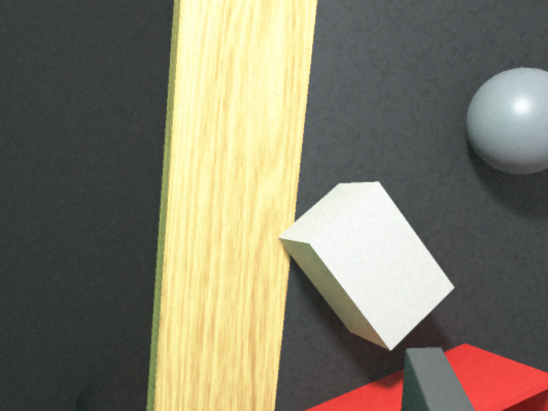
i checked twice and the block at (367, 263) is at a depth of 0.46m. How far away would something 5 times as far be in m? That comes to 2.3m.
